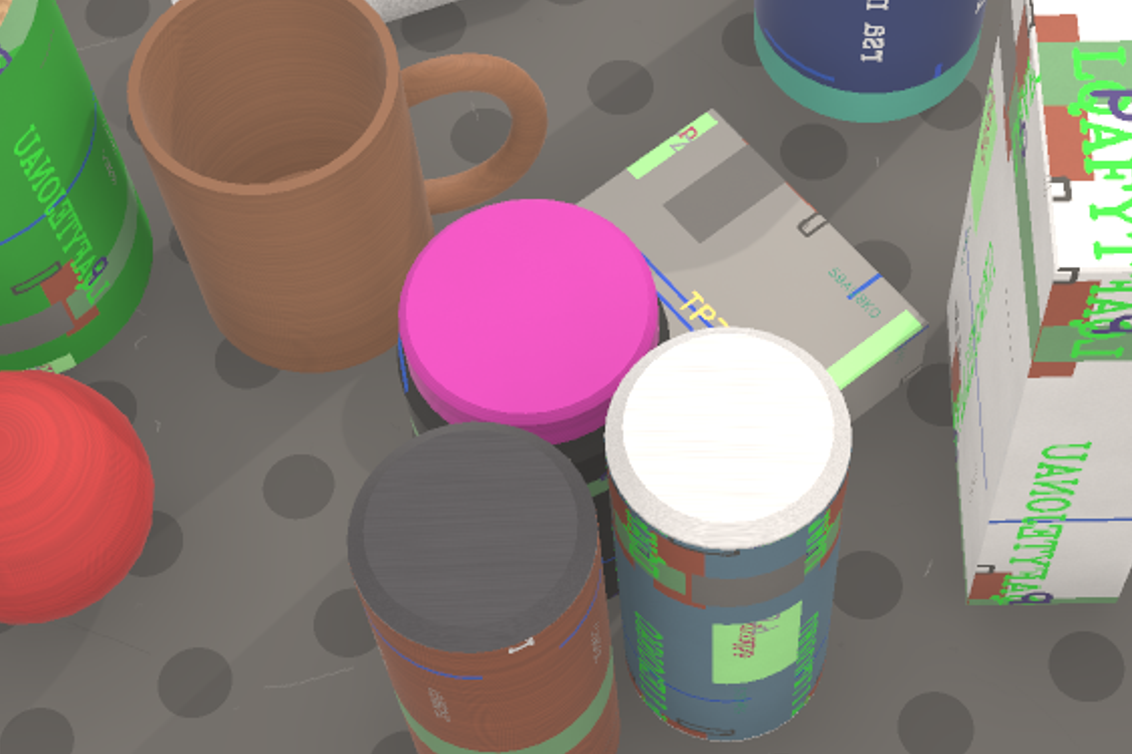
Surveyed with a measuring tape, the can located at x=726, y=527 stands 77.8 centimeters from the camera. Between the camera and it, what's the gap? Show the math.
Distance = 77.8 cm (from the question)
So the depth is 77.8 cm.
